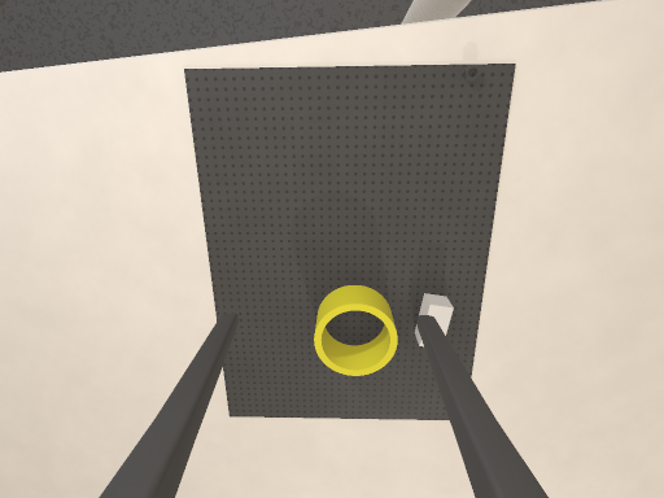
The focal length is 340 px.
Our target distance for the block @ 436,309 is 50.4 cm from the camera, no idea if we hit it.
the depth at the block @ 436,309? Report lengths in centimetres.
38.4
